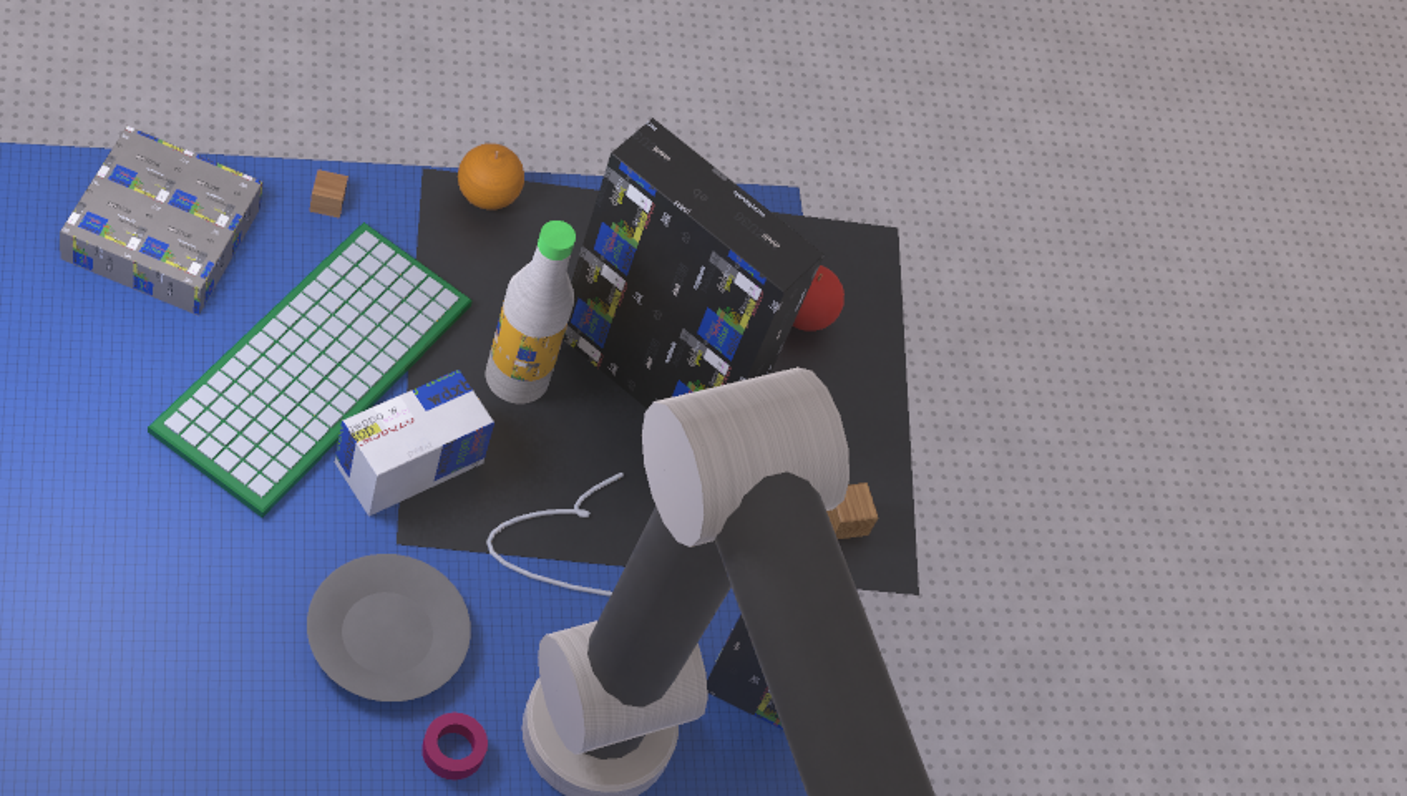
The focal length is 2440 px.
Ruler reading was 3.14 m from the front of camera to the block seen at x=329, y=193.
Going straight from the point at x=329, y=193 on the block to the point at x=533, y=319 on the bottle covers 0.39 m.
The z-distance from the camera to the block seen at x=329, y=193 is 3.14 m.
